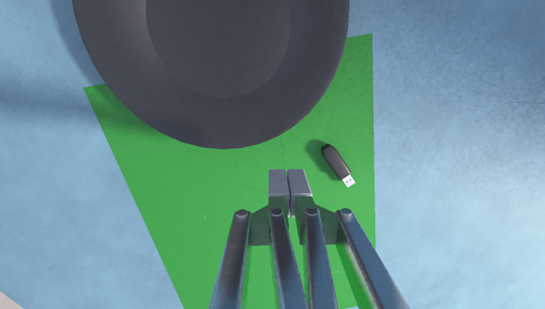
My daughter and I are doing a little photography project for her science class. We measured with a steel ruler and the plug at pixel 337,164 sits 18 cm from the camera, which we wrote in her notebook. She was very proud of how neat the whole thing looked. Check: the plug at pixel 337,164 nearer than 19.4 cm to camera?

Yes.

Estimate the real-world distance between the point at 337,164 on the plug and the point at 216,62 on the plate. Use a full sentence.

A string stretched from the point at 337,164 on the plug to the point at 216,62 on the plate would measure 11.6 cm.

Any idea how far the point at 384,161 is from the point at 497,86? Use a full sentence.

Taking depth into account, the point at 384,161 and the point at 497,86 are 10.1 cm apart.

